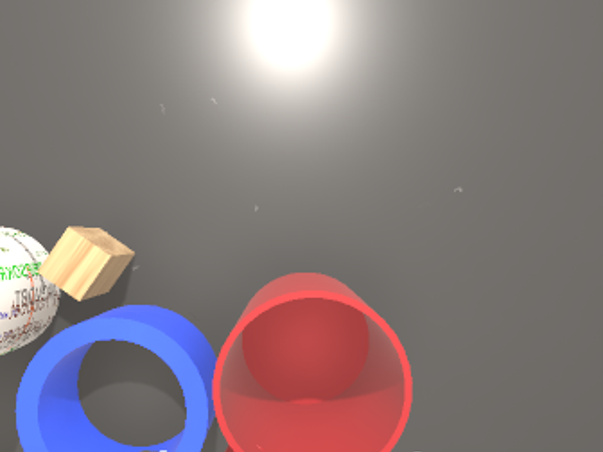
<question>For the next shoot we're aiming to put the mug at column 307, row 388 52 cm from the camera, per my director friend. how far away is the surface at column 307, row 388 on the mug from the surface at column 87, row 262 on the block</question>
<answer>14.5 cm.</answer>
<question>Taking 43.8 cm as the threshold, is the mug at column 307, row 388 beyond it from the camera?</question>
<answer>Nope.</answer>
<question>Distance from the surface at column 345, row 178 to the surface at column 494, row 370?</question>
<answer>14.8 cm.</answer>
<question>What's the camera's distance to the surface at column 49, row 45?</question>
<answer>30.2 cm.</answer>
